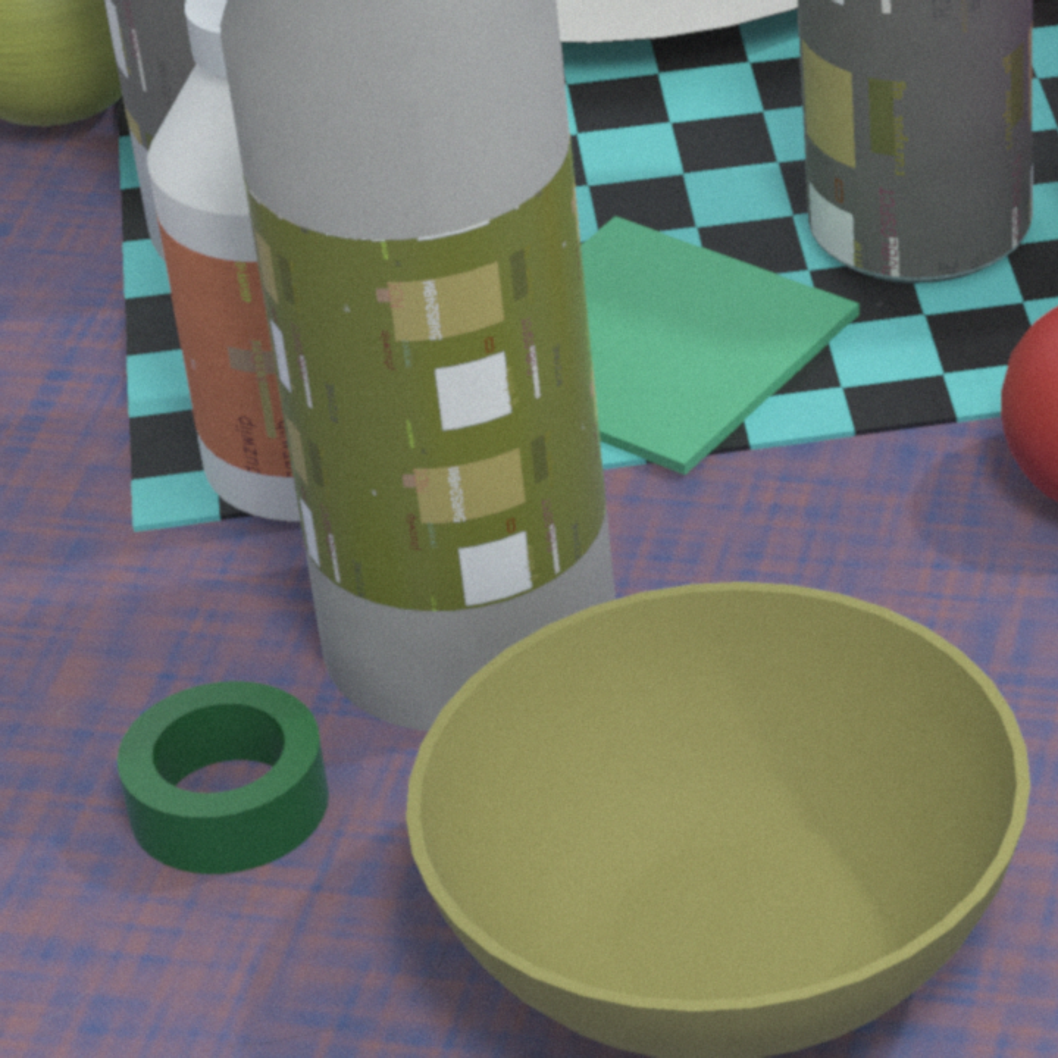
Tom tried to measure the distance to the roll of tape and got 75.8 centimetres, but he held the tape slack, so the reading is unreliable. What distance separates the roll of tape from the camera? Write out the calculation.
Real span ≈ 4.7 cm
Edge pixels: (124, 795), (322, 759)
Span in pixels = √((322 − 124)² + (795 − 759)²) = 201 px
Focal length ≈ 3720 px
Distance = focal length × real span / span in pixels = 3720 × 4.7 / 201 = 87.0 cm
